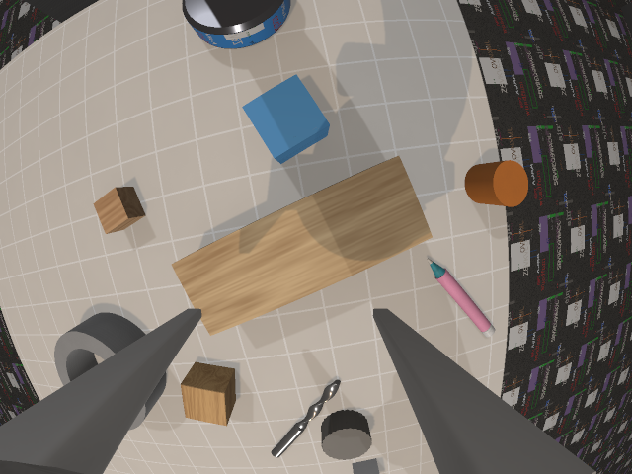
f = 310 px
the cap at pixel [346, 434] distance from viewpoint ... 235 mm
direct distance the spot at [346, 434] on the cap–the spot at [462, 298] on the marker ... 158 mm
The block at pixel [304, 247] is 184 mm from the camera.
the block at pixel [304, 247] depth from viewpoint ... 184 mm
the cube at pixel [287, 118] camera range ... 183 mm
